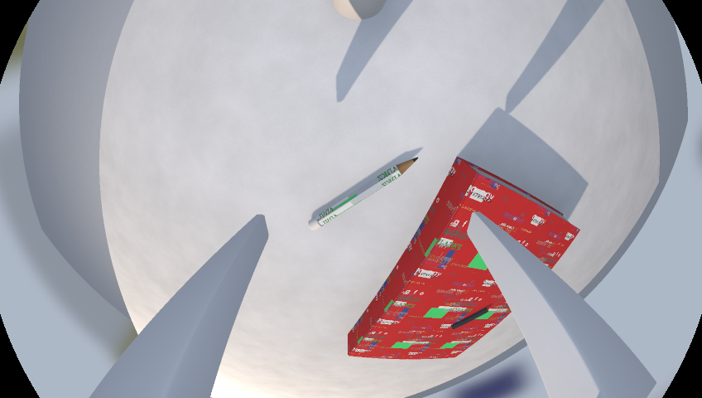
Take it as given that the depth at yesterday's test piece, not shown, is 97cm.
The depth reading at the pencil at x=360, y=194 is 14.8cm.
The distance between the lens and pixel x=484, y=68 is 11.4cm.
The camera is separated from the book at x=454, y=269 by 15.5cm.
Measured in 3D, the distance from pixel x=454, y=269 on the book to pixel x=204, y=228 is 20.8cm.
